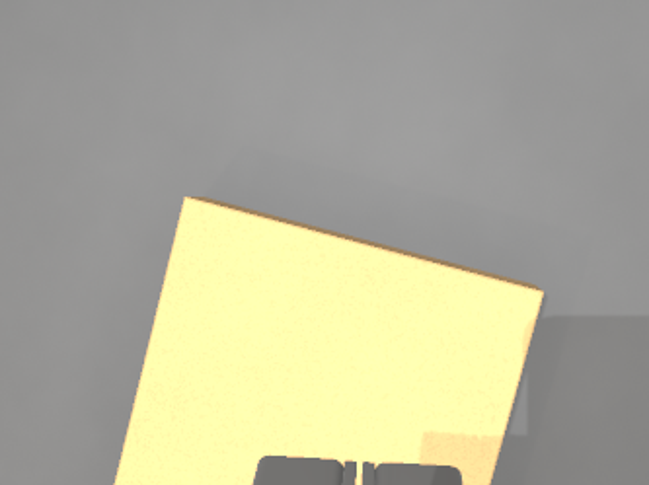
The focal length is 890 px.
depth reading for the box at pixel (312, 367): 340 millimetres.
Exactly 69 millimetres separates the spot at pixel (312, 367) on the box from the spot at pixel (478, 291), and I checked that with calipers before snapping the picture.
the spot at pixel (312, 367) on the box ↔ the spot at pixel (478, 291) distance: 69 millimetres.
